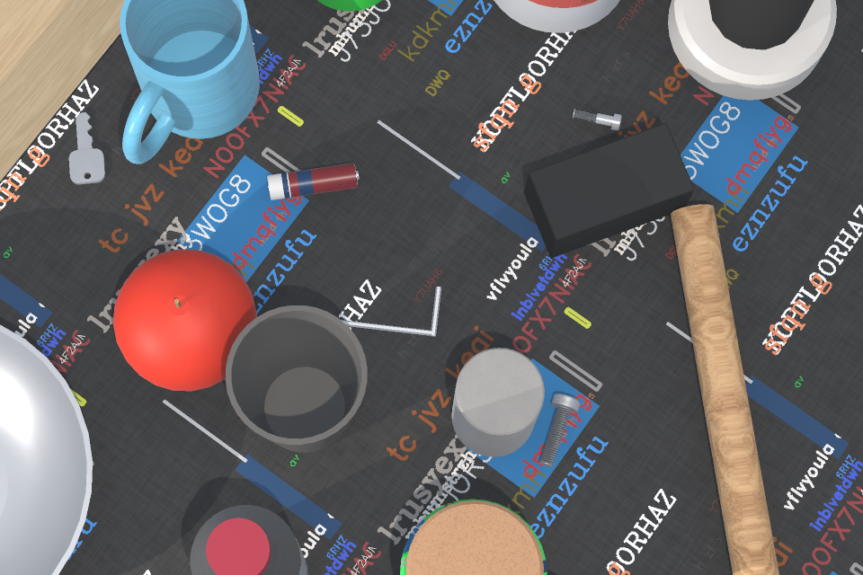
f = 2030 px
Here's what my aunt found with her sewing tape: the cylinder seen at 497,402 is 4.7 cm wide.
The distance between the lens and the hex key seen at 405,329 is 118.2 cm.
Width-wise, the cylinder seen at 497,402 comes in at 4.7 cm.
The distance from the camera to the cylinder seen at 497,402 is 109.3 cm.
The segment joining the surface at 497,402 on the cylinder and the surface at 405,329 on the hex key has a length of 10.8 cm.
